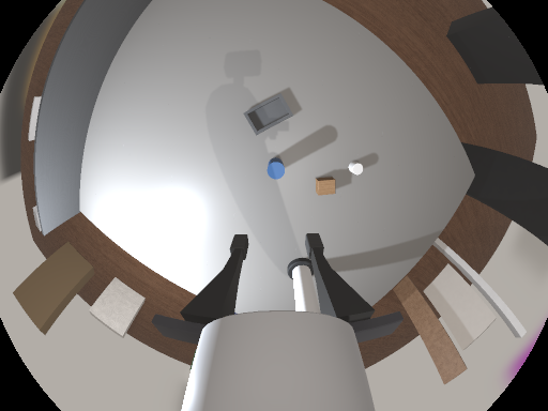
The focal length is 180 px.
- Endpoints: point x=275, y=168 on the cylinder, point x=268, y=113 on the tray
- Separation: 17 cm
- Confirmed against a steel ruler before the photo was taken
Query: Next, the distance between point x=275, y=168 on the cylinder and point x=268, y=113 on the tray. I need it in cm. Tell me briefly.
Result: The distance from point x=275, y=168 on the cylinder to point x=268, y=113 on the tray is 17 cm.
